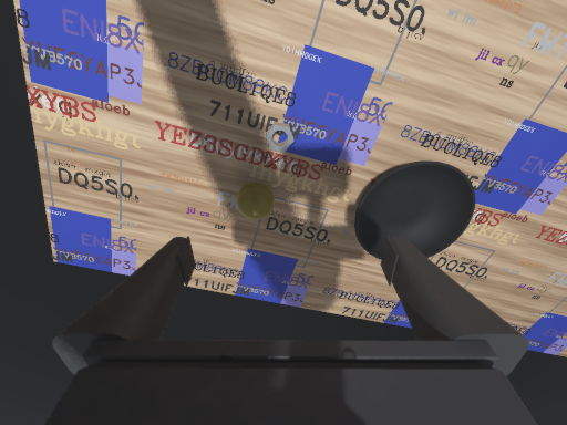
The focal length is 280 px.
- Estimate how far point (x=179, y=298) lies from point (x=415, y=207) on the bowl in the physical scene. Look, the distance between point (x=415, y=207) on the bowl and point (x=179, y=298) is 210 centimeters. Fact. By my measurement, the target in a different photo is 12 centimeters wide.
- 210 centimeters
